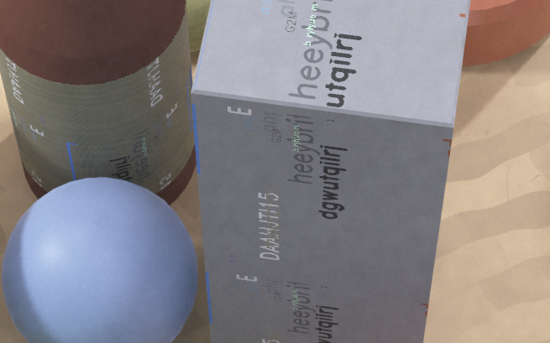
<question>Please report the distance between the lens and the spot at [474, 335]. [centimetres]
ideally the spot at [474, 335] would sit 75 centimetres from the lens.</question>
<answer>67.4 centimetres</answer>
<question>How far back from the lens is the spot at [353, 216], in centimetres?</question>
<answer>53.6 centimetres</answer>
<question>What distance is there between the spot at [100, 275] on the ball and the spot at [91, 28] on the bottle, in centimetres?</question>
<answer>8.1 centimetres</answer>
